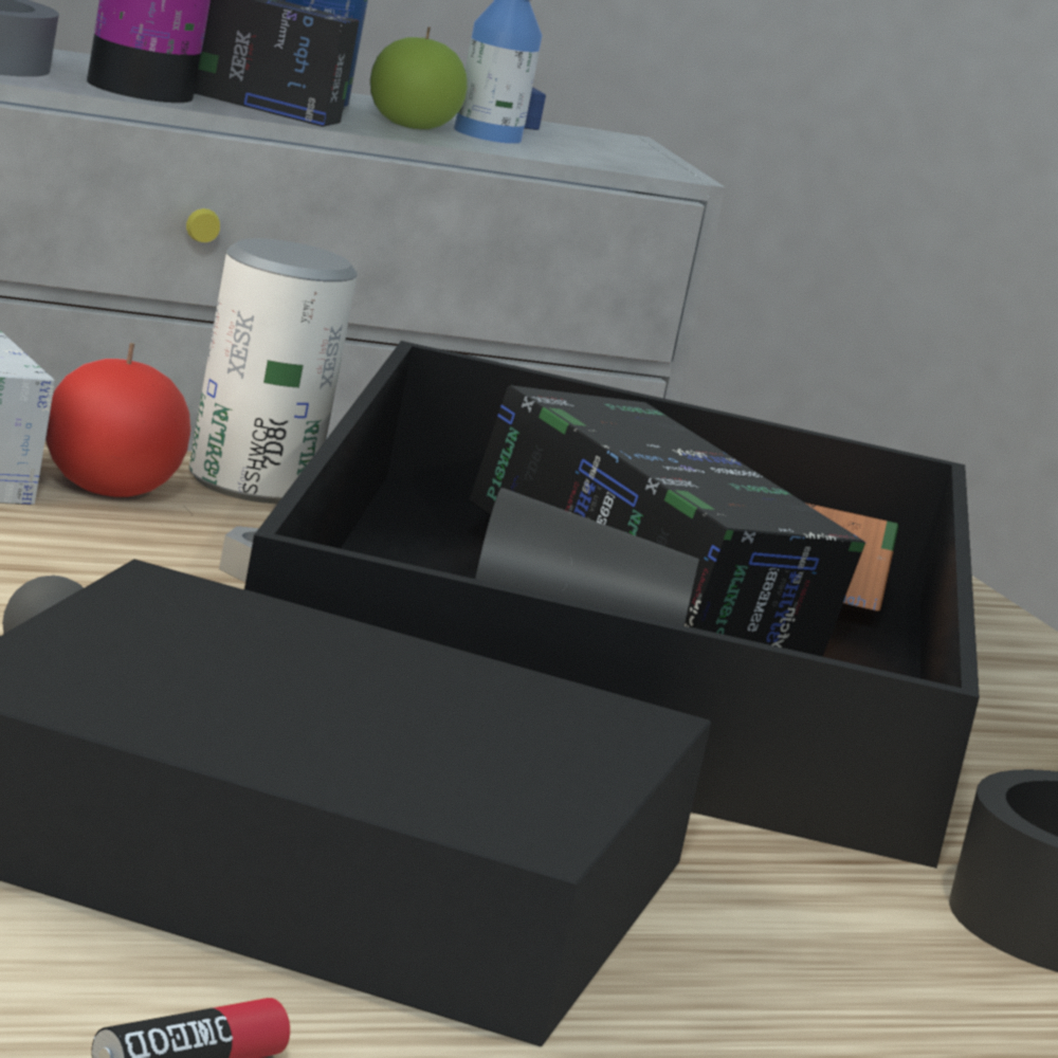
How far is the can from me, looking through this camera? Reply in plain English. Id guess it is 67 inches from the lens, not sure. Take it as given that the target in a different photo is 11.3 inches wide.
64.5 inches from the camera.
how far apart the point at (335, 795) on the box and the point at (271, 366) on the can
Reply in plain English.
Looks like 21.4 inches.
